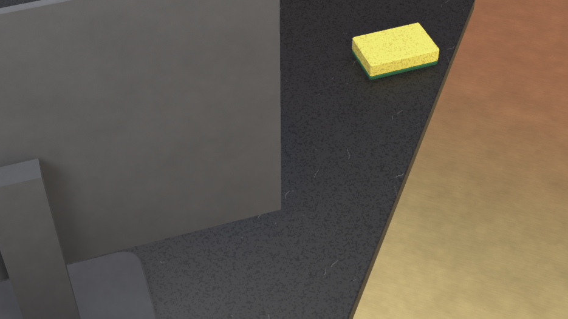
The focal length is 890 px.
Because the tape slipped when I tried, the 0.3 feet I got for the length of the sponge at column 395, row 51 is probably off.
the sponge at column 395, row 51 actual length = 0.4 feet
